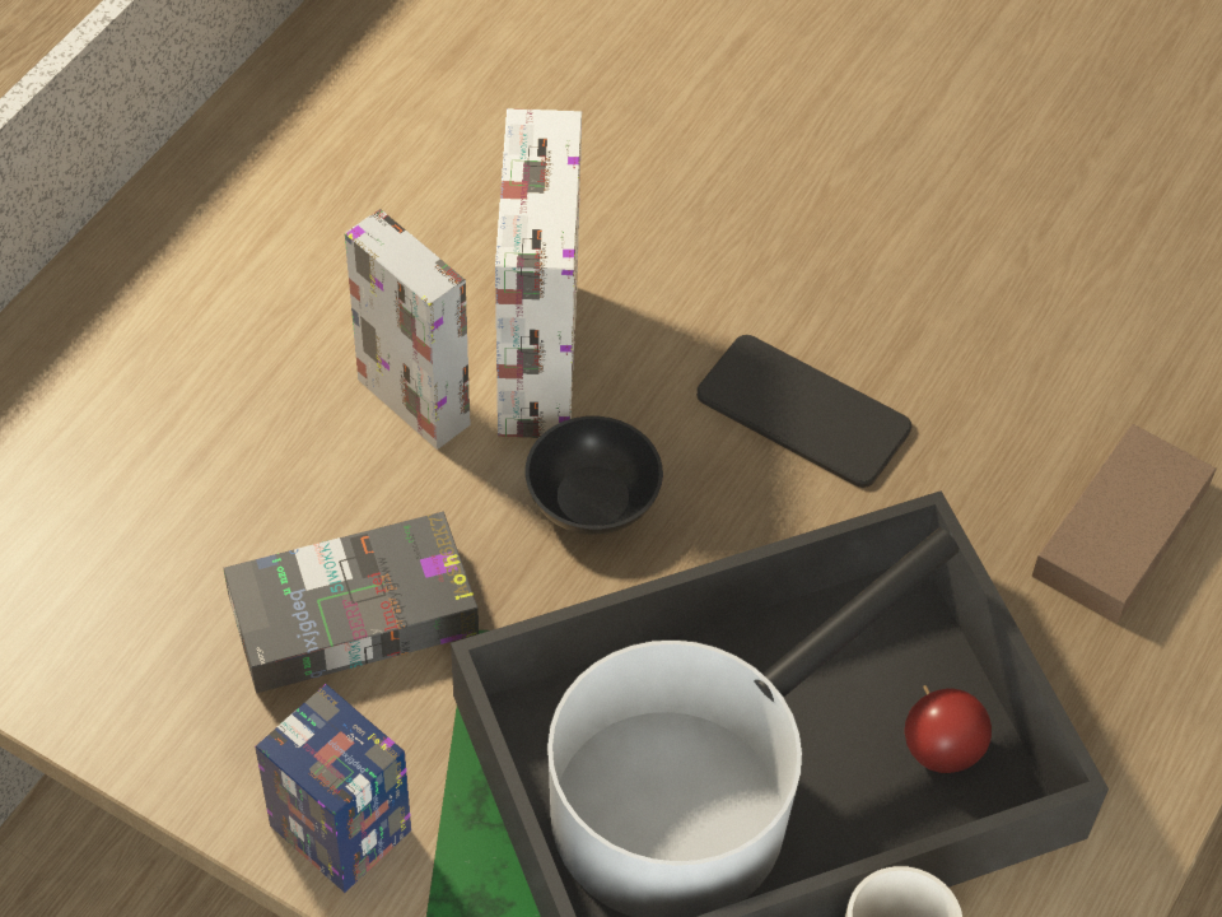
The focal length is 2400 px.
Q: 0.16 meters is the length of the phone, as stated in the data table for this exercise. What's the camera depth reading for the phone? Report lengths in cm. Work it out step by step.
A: Actual size ~ 16.0 cm, as given
Edge pixels: (716, 362), (891, 456)
Size in pixels = sqrt((891 - 716)**2 + (456 - 362)**2) = 199 px
Distance = focal length * actual size / size in pixels = 2400 * 16.0 / 199 = 193.0 cm
